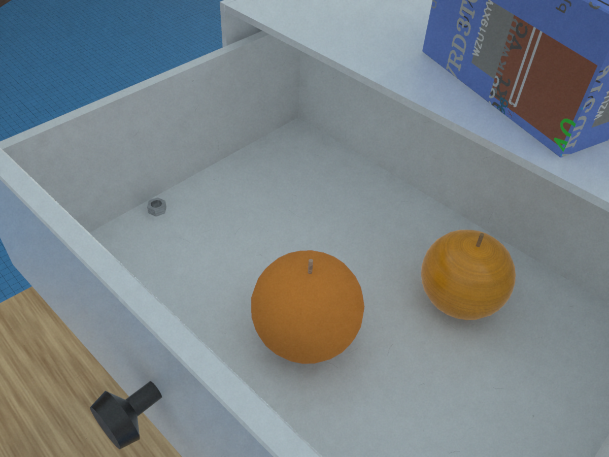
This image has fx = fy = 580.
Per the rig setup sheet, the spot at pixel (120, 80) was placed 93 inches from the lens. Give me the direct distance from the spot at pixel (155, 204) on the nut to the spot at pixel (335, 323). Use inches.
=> 7.8 inches
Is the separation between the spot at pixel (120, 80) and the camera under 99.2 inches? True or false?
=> true
